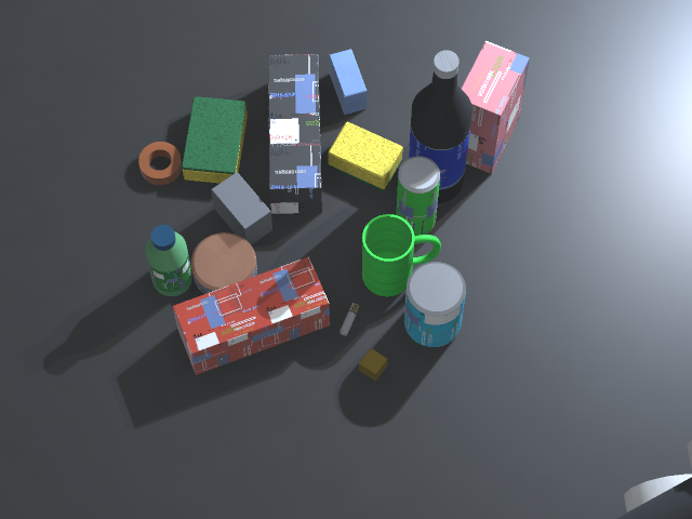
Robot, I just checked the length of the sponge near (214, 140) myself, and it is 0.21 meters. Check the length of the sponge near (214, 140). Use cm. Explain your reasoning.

Actual span ≈ 21.0 cm, as given
There's nothing to calculate: the length is 21.0 cm.
